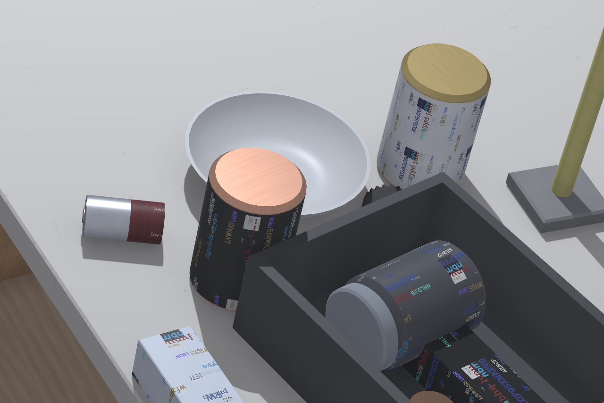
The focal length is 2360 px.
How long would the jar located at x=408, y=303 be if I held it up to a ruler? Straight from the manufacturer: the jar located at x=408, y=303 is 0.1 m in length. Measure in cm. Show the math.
Physical span ≈ 10.0 cm (from the question)
Answer: 10.0 cm
